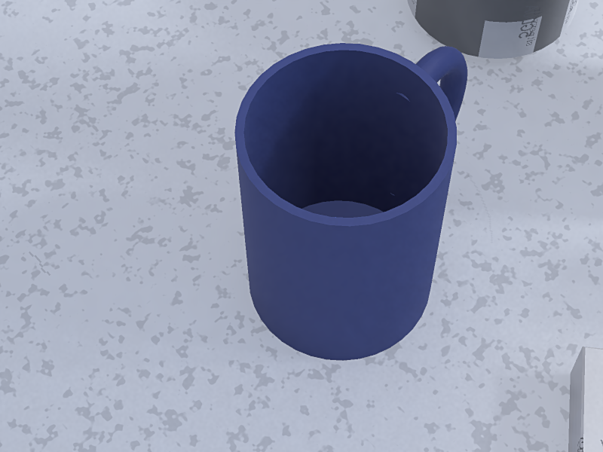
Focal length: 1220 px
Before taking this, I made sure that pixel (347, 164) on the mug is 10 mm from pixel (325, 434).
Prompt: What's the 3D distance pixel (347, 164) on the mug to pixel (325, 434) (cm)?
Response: Roughly 10.3 centimetres. The 10 mm figure must have the wrong number or unit.

